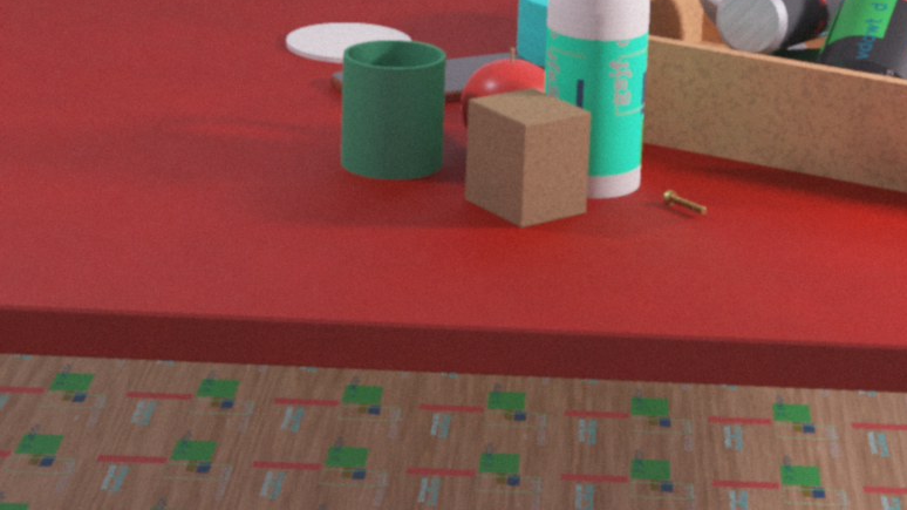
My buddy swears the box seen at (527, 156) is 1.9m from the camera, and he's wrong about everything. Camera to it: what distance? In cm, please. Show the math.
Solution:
Real size ≈ 7.8 cm
Edge pixels: (466, 155), (587, 159)
Size in the image = √((587 − 466)² + (159 − 155)²) = 121 px
Focal length ≈ 2540 px
Distance from the camera = focal length × real size ÷ size in the image = 2540 × 7.8 ÷ 121 = 163.7 cm
